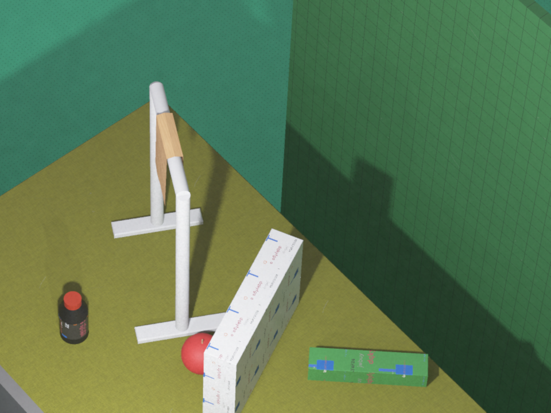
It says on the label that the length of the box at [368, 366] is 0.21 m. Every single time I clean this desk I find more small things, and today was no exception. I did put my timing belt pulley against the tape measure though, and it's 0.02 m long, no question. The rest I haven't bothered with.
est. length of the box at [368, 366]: 0.21 m
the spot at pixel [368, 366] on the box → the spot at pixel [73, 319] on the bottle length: 0.52 m
